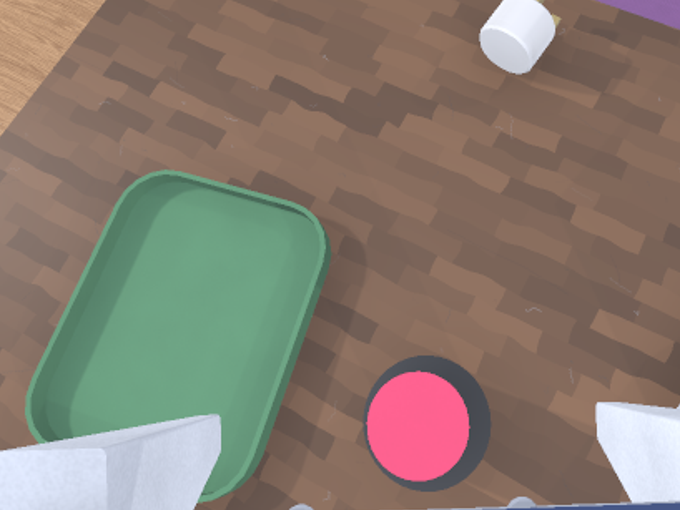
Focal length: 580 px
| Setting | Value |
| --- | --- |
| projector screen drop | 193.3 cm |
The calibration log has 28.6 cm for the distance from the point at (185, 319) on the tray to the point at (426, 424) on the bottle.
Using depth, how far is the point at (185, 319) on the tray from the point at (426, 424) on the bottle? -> 28.6 cm
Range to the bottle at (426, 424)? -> 24 cm
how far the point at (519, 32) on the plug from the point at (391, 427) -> 33 cm
